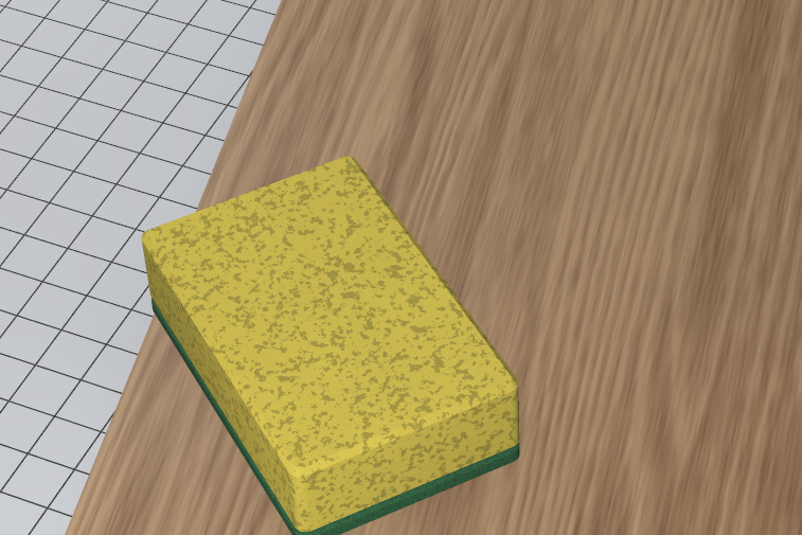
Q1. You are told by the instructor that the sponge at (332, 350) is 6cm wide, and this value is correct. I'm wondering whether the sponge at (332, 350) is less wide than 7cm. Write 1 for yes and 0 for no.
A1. 1

